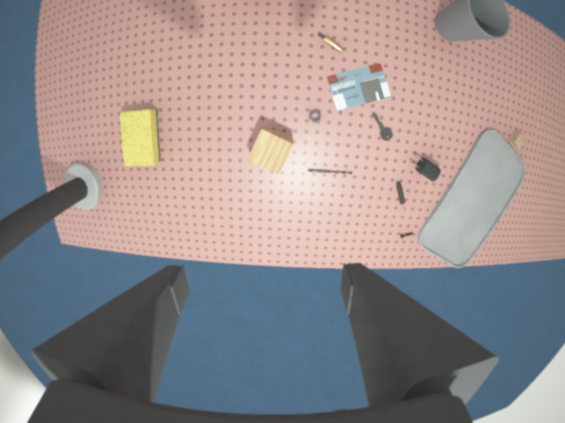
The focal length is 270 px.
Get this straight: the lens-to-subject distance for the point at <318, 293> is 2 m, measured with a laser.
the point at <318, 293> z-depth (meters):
2
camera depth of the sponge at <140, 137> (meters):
0.444
